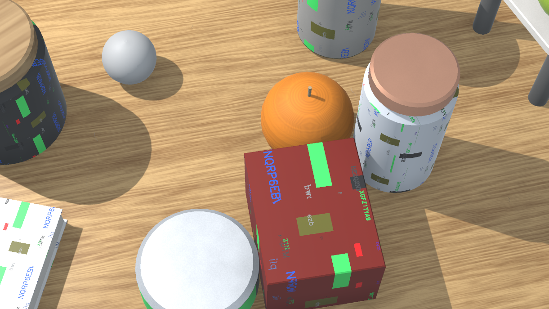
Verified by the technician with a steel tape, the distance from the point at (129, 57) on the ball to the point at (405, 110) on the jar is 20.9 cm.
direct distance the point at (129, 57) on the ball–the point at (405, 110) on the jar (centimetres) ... 20.9
